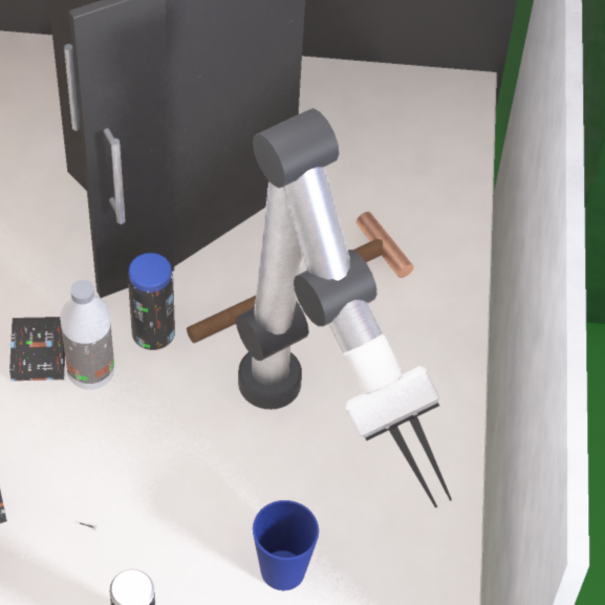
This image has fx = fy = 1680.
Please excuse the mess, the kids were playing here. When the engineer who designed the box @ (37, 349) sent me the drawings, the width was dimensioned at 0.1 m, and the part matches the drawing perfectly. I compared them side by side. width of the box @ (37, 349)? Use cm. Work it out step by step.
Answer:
Physical size ~ 10.0 cm (as stated)
Answer: 10.0 cm
